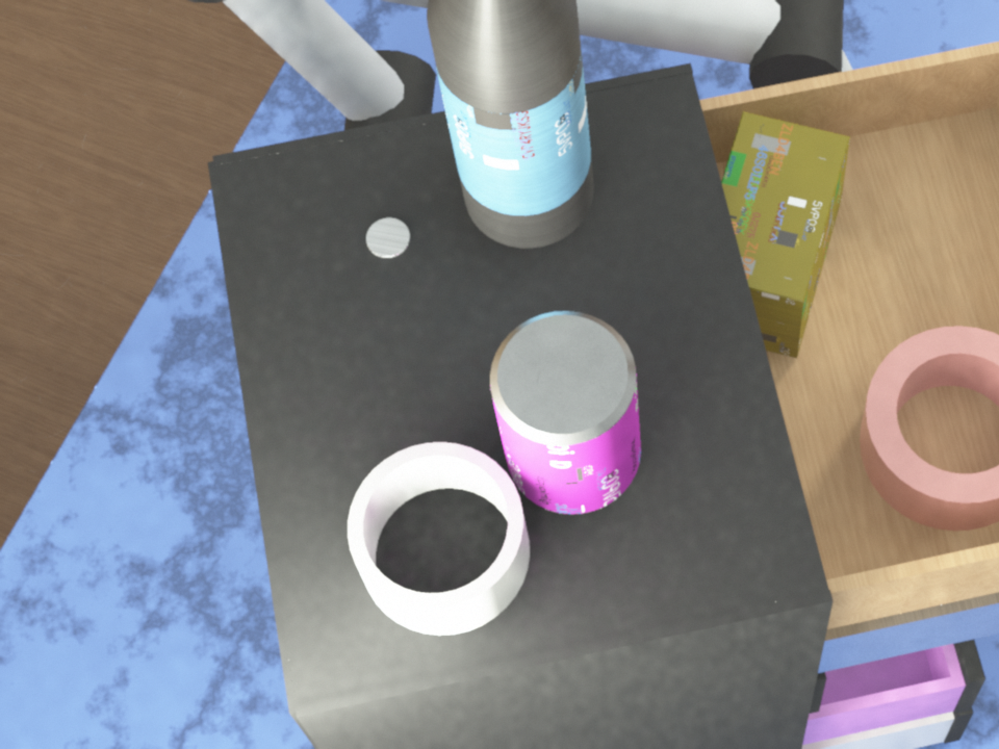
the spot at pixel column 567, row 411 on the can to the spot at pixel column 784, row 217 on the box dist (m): 0.24
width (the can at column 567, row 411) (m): 0.07
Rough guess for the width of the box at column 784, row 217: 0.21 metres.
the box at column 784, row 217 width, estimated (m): 0.06
